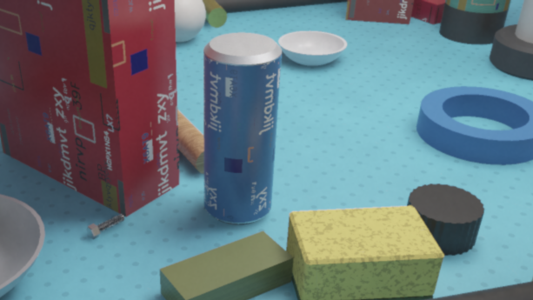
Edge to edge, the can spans 5 centimetres.
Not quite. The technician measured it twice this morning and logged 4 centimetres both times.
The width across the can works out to 4 centimetres.
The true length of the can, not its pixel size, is 11 centimetres.
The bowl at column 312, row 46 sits 62 centimetres from the camera.
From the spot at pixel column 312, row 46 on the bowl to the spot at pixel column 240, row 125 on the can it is 31 centimetres.
